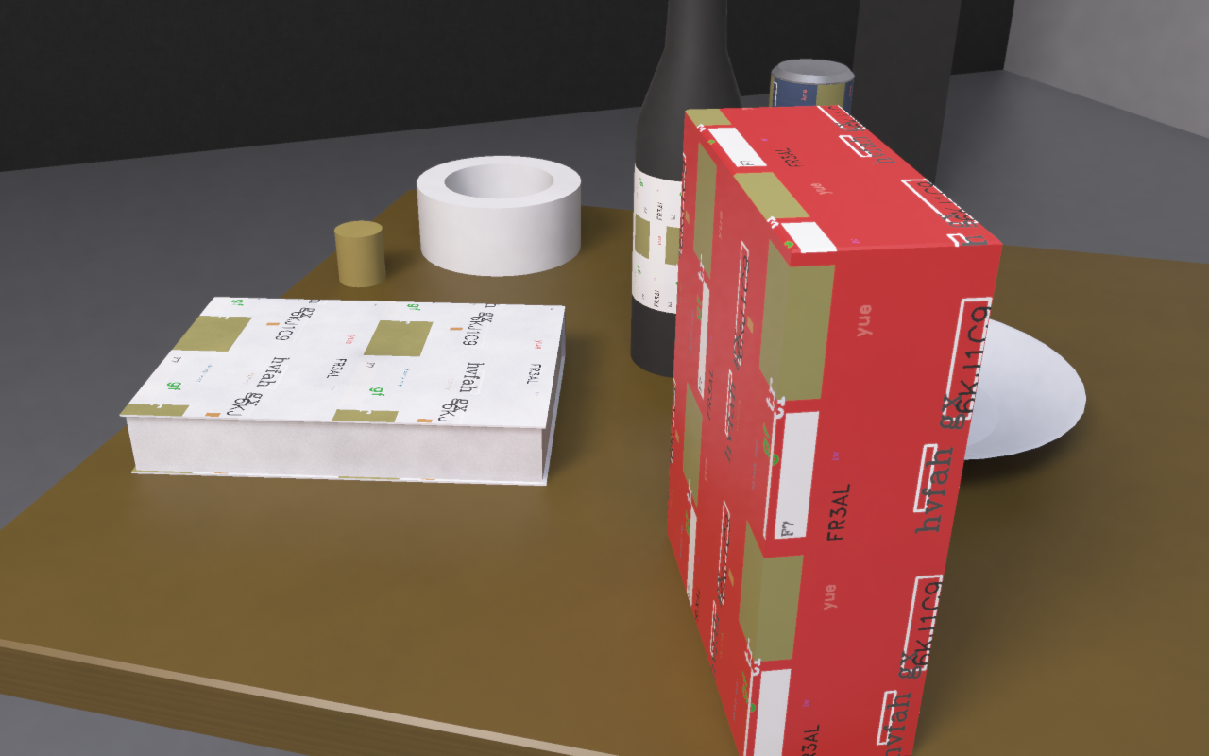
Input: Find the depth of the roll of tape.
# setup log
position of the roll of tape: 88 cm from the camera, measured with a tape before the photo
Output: 88 cm
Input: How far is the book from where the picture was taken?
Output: 65.7 cm
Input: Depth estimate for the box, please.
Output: 39.2 cm
